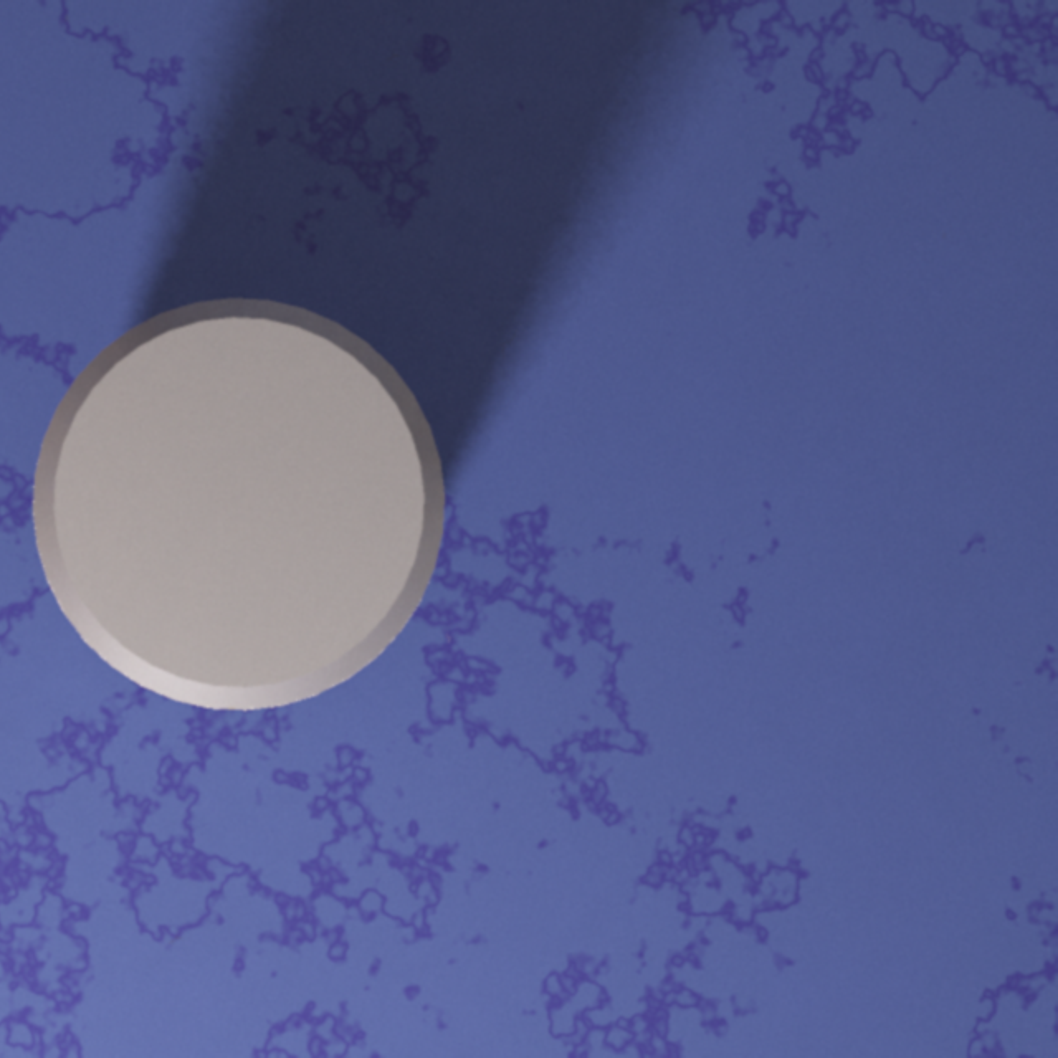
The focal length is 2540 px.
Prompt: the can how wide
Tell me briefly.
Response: About 0.073 meters across.

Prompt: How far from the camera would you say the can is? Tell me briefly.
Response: Roughly 0.452 meters.

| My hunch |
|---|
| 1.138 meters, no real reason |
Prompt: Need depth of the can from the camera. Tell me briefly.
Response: 0.452 meters from the camera.

